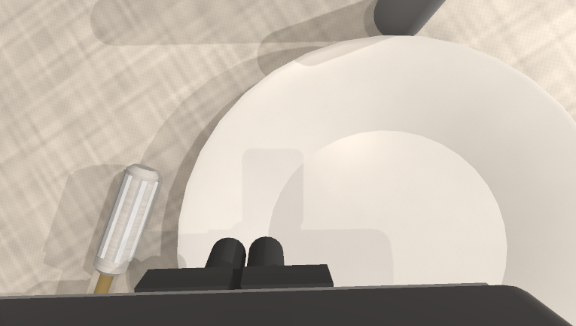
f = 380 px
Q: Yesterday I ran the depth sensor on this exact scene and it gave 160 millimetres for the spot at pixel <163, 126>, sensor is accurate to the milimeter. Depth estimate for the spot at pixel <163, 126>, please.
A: 160 millimetres.
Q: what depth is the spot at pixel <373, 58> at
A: Approximately 143 millimetres.
